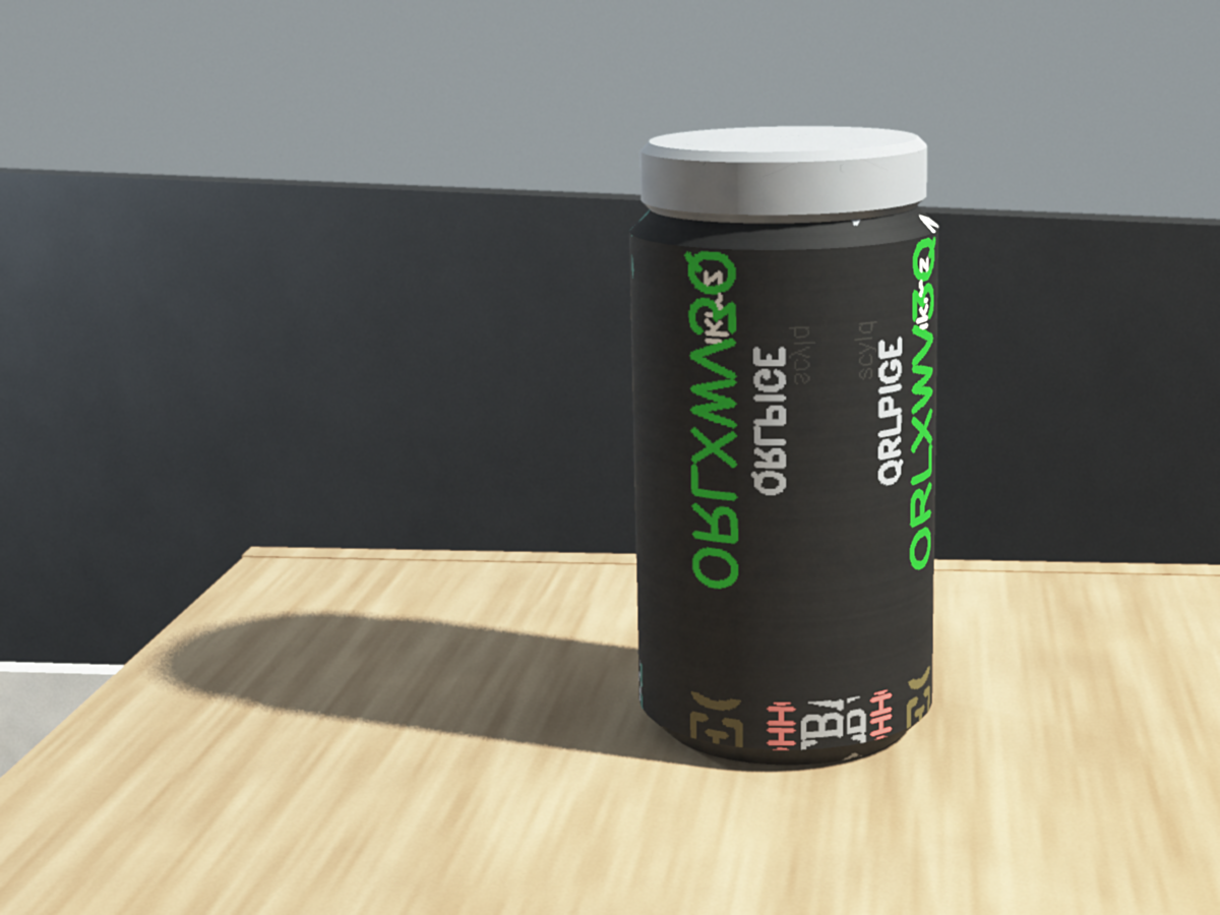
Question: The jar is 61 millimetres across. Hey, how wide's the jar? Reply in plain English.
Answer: The width of the jar is 61 millimetres.

